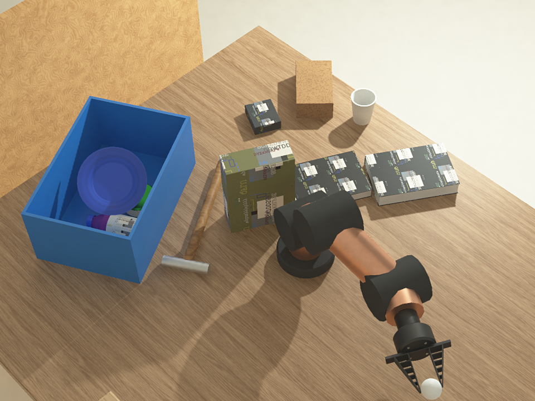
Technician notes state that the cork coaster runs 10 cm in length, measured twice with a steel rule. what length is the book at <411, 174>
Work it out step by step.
Depth ~ 234.3 cm
Endpoints: (370, 180), (452, 167)
Apparent size = sqrt((452 - 370)**2 + (180 - 167)**2) = 83 px
Focal length ~ 960 px
True size = depth * apparent size / focal length = 234.3 * 83 / 960 = 20.3 cm
